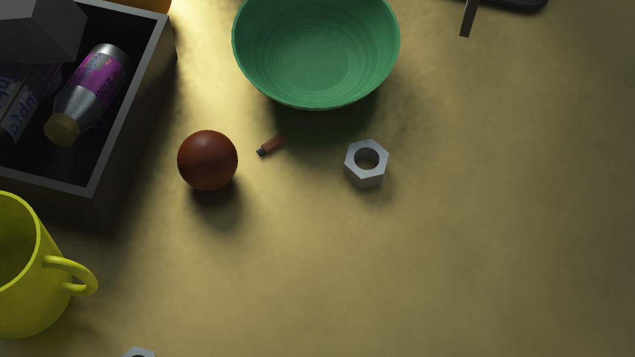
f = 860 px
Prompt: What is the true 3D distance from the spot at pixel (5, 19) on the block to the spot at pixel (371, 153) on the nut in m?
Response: 0.353

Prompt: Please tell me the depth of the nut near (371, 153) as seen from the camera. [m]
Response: 0.825

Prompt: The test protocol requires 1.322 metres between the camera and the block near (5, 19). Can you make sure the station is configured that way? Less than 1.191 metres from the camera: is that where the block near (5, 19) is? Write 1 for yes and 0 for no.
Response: 1

